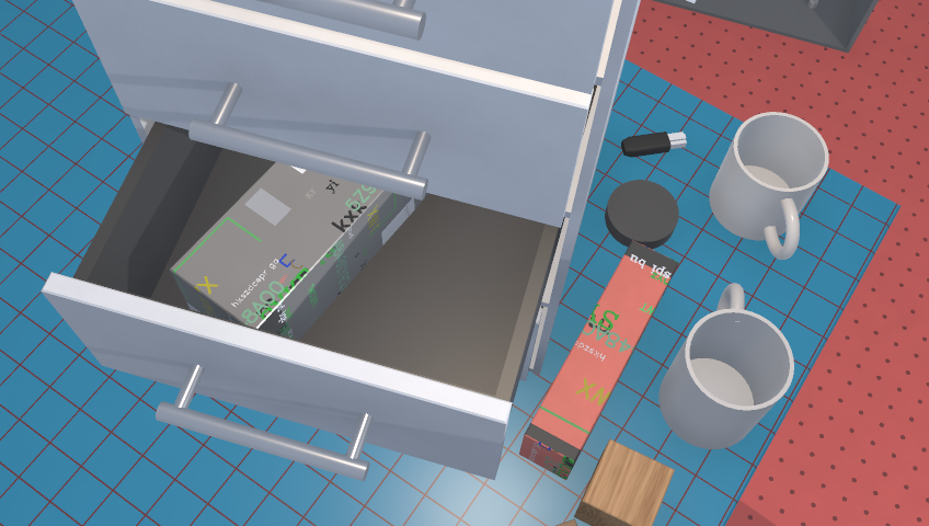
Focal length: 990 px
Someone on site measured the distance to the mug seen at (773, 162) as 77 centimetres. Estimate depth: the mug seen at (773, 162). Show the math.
Depth = 77.0 cm (as stated)
There's nothing to calculate: the depth is 77.0 cm.
